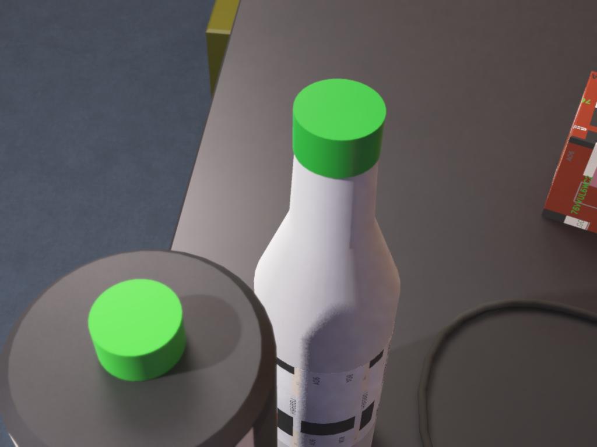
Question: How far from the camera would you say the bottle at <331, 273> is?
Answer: 29.6 centimetres

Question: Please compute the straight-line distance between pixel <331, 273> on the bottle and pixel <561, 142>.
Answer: 35.2 centimetres

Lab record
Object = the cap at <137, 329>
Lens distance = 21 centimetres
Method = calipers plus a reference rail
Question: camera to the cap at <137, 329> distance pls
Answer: 21 centimetres

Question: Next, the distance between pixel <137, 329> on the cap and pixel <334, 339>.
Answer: 12.7 centimetres

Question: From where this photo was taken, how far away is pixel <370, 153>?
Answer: 27 centimetres

